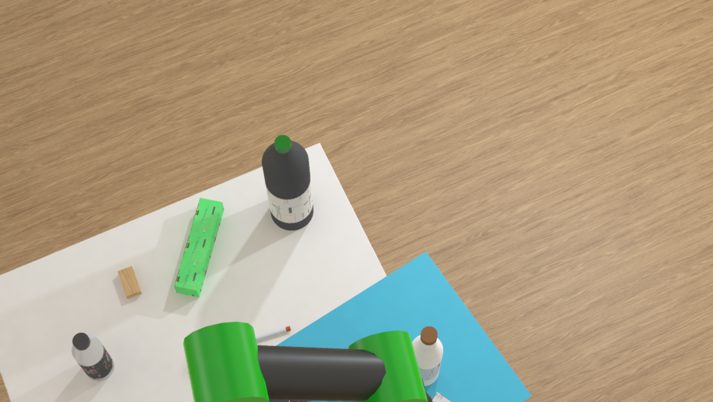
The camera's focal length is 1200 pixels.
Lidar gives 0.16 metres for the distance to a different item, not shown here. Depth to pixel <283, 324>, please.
2.36 metres

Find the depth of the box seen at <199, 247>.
2.39 metres

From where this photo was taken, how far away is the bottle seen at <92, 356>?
2.2 metres

